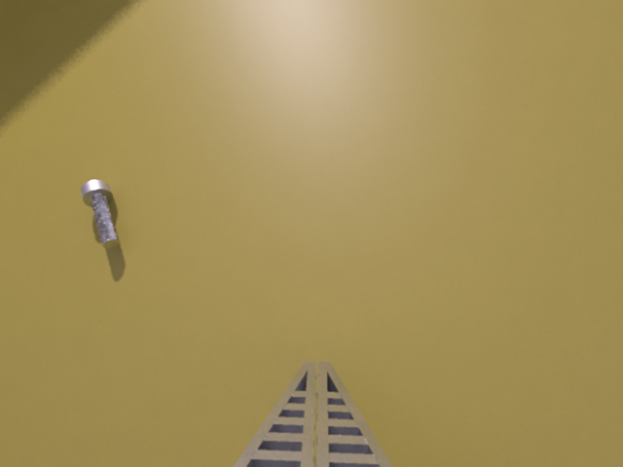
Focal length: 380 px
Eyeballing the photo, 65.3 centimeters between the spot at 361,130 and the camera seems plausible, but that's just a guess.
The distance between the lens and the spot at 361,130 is 19.6 centimeters.
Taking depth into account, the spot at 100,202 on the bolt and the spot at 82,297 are 5.2 centimeters apart.
